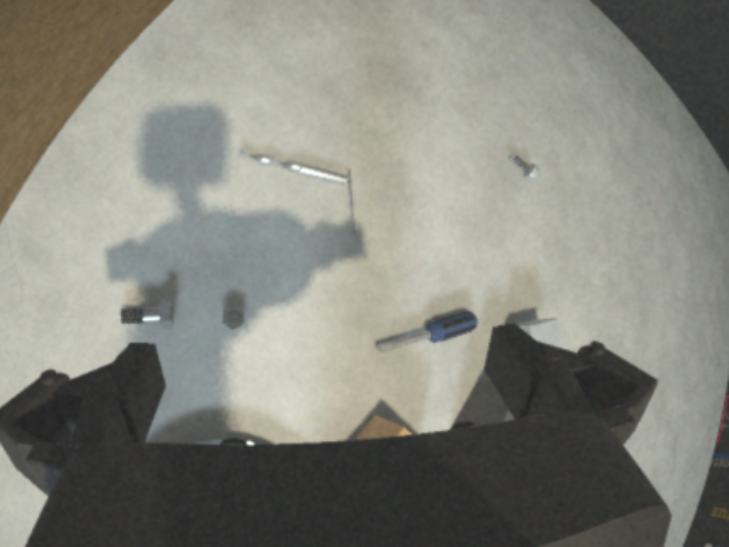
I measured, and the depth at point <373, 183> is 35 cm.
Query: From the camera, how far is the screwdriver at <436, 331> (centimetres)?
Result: 32.9 cm.
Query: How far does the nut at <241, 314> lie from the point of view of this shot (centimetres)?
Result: 28.4 cm.
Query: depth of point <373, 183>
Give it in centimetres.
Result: 35 cm.
